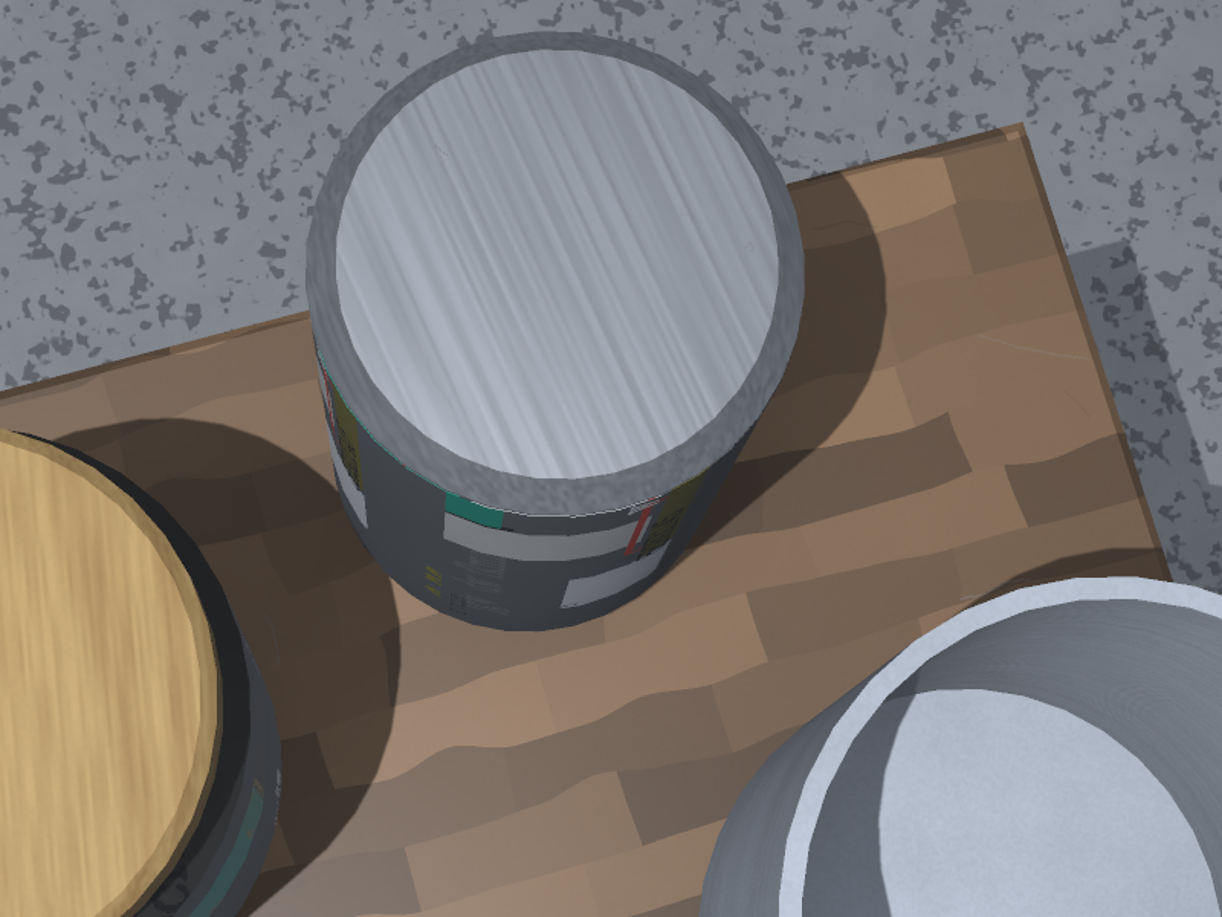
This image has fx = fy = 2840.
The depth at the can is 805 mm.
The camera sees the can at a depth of 805 mm.
